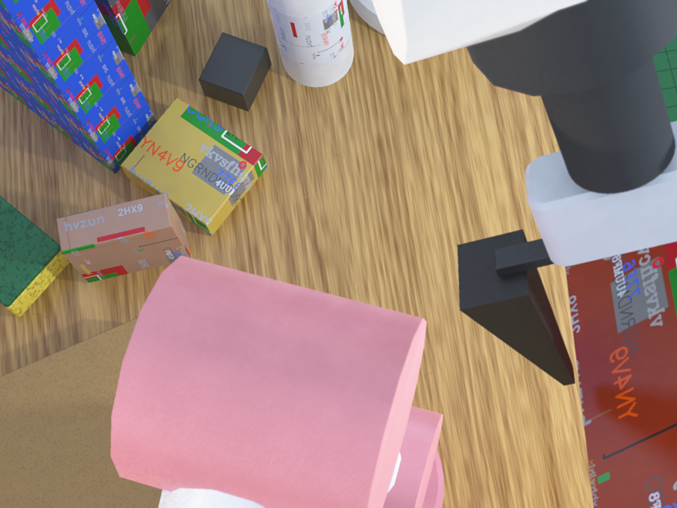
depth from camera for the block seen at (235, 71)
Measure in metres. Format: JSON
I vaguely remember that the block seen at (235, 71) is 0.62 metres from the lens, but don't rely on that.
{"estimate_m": 0.995}
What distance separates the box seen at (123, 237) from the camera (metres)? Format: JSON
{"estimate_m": 0.908}
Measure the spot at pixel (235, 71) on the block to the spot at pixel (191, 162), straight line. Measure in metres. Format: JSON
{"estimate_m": 0.084}
